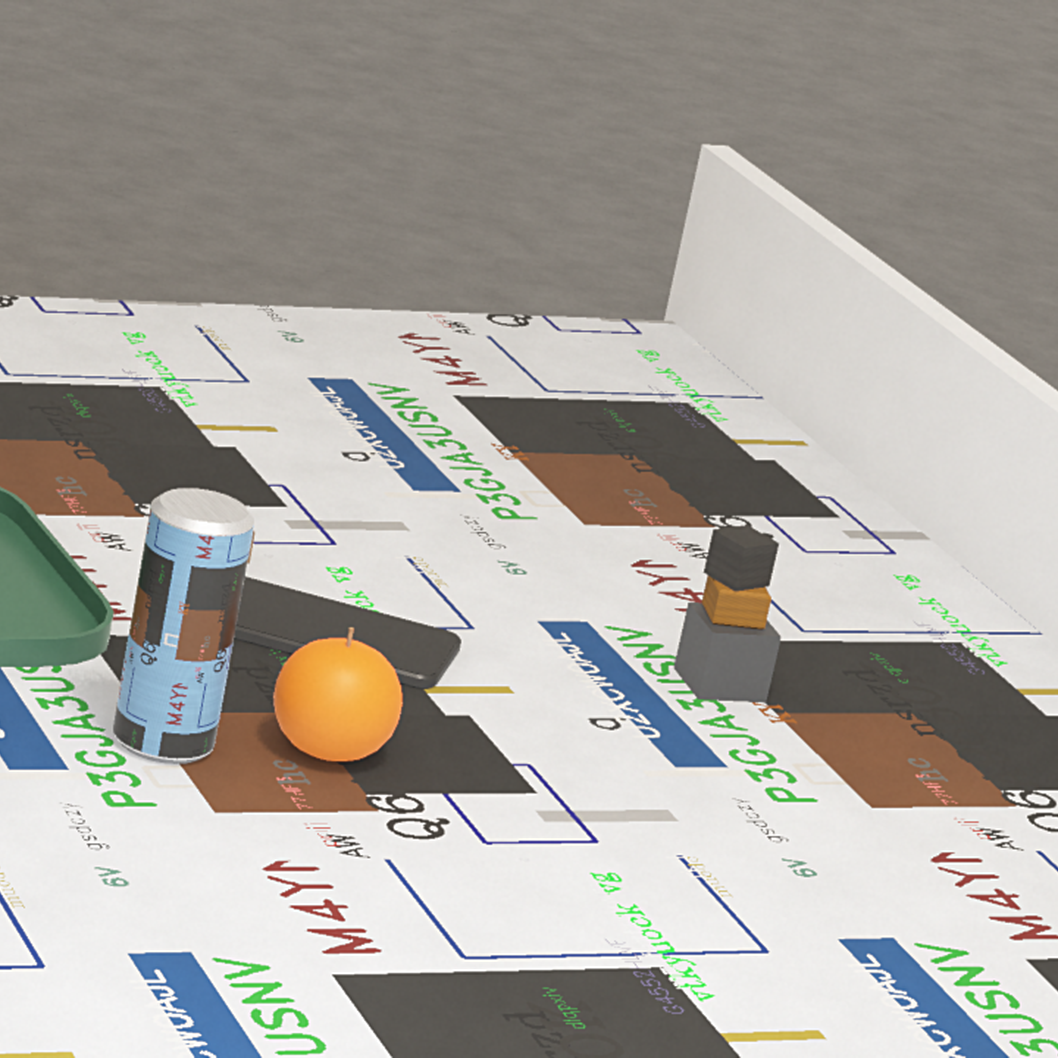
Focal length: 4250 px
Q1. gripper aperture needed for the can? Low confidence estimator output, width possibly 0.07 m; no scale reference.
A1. ~0.05 m

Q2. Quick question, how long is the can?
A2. ~0.14 m

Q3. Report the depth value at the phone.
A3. ~2.36 m

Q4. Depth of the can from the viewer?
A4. ~2.14 m

